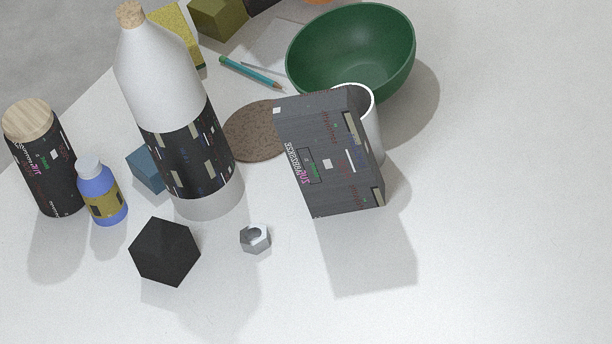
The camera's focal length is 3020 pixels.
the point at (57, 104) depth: 484 cm
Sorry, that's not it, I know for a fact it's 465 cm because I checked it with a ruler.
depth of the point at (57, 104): 465 cm
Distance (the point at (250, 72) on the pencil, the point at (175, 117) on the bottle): 27 cm
